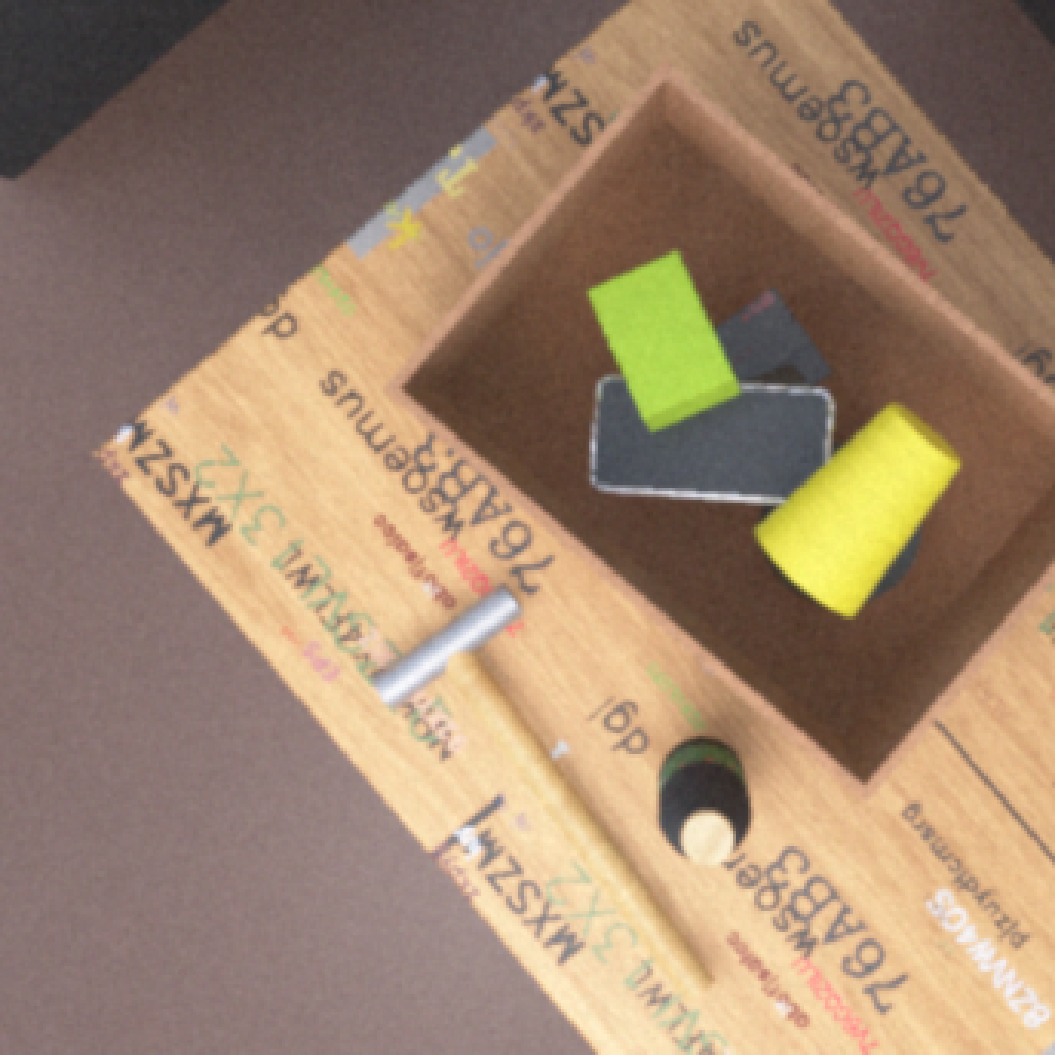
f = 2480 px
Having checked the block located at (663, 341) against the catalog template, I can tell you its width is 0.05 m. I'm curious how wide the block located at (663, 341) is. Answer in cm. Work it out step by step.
True span ~ 5.0 cm (as stated)
So the width is 5.0 cm.
